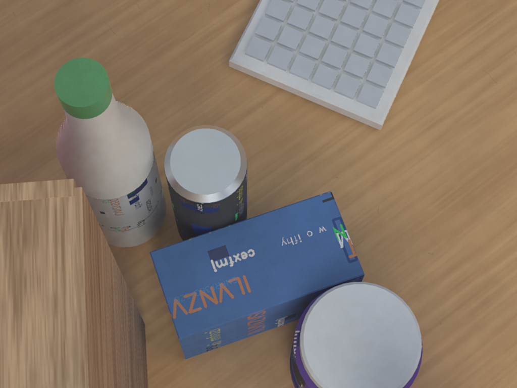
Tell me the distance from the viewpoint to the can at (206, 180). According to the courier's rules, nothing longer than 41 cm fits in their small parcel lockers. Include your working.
True size: about 5.1 cm
Endpoints: (168, 188), (246, 170)
Size in pixels = sqrt((246 - 168)^2 + (188 - 170)^2) = 80 px
Focal length: about 1060 px
Distance = focal length * true size / size in pixels = 1060 * 5.1 / 80 = 67.6 cm
